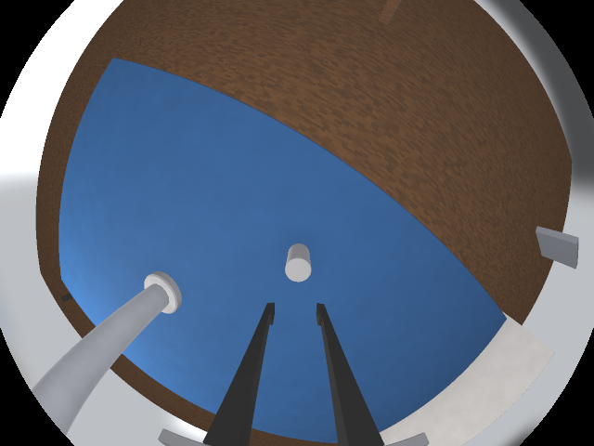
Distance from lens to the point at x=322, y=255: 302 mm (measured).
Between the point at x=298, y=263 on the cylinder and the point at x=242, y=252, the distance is 112 mm.
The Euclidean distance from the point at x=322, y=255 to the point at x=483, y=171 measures 1817 mm.
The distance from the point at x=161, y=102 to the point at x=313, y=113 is 1006 mm.
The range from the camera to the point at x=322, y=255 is 302 mm.
